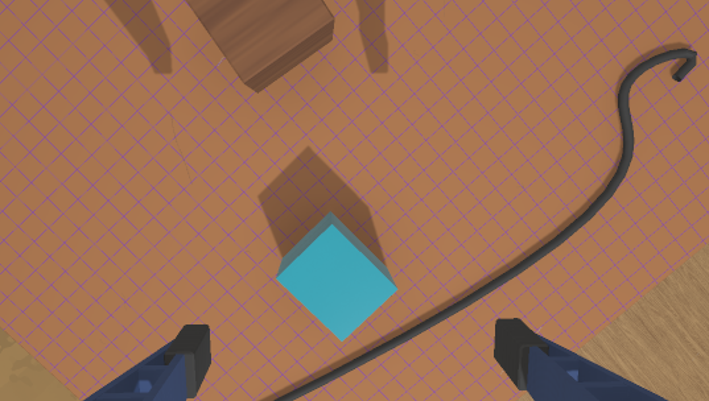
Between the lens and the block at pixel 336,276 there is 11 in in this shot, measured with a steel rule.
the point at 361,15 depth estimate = 12 in
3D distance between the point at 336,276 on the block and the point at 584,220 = 7.1 in
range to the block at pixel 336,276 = 11 in
